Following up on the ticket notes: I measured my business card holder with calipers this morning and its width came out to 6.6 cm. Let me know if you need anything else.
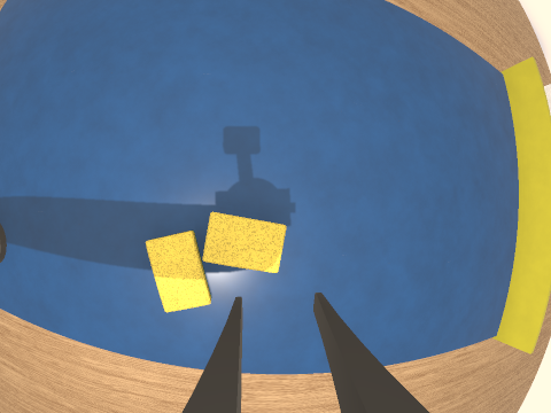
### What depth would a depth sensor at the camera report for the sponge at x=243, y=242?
33.6 cm

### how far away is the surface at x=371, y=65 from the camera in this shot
42.8 cm

